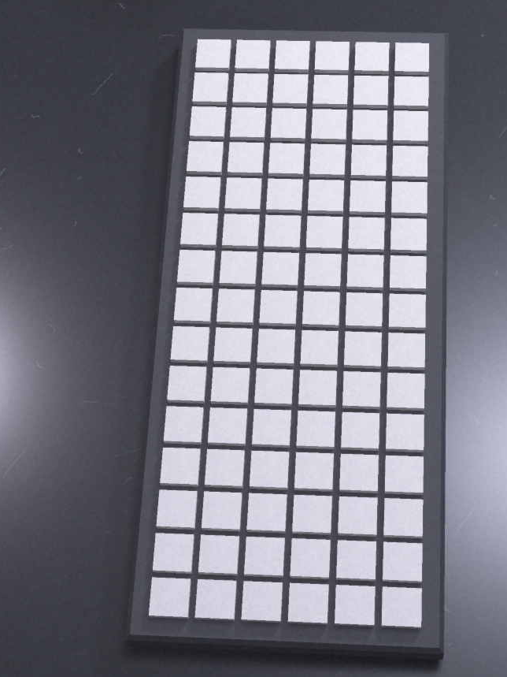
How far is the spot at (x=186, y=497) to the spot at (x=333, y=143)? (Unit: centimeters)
18.5 cm
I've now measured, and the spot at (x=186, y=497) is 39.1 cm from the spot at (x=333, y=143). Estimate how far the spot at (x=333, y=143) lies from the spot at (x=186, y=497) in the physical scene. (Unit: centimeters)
Based on your figure, 39.1 cm.
